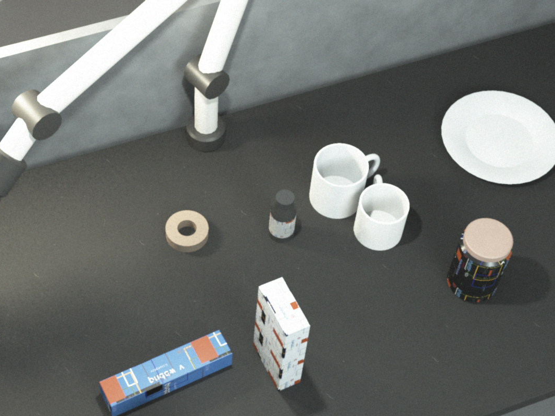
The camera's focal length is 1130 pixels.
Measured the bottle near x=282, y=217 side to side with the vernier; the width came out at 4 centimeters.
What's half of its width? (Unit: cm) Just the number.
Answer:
2
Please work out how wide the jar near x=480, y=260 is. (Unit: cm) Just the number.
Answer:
8
